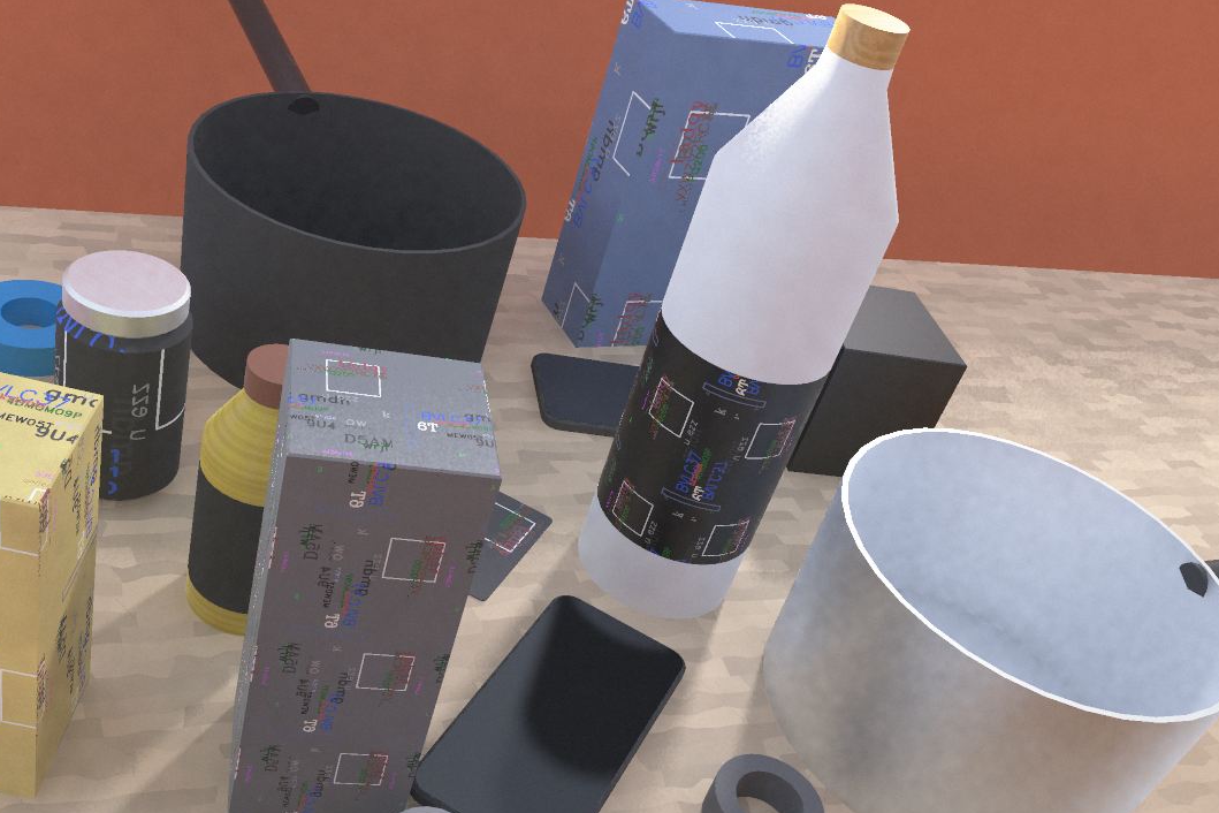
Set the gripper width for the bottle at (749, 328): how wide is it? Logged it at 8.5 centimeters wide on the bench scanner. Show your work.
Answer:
Physical size ≈ 8.5 cm (given)
There's nothing to calculate: the width is 8.5 cm.
